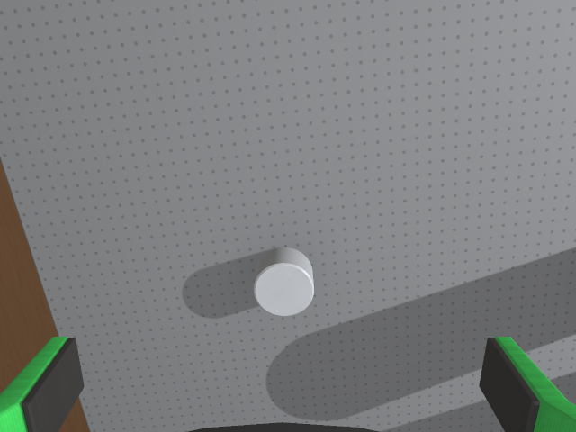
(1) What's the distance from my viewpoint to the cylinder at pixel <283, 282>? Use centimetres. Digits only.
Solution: 30.5
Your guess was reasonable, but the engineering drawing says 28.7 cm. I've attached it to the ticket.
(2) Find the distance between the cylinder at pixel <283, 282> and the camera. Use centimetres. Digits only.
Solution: 28.7
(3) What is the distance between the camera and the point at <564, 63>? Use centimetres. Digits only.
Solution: 26.5
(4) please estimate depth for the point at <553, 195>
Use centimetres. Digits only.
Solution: 29.2
